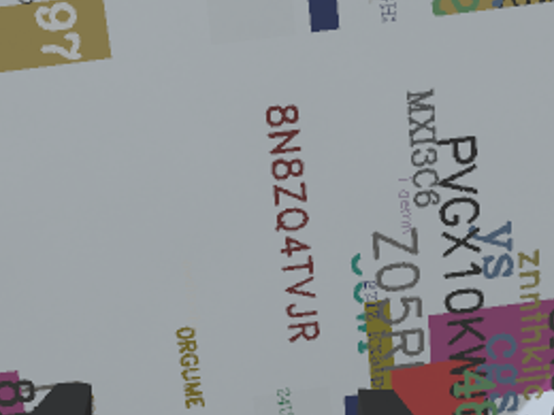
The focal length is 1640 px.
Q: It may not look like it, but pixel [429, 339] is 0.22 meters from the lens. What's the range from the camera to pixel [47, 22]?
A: 0.197 meters
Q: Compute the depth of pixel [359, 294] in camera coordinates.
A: 0.216 meters
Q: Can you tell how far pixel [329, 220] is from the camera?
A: 0.211 meters
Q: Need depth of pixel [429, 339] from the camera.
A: 0.22 meters
